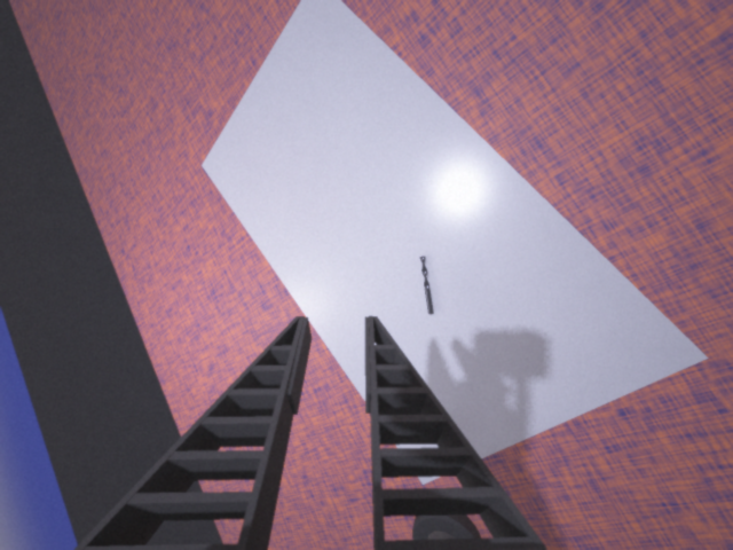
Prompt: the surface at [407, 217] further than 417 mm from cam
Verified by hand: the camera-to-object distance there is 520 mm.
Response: Yes.

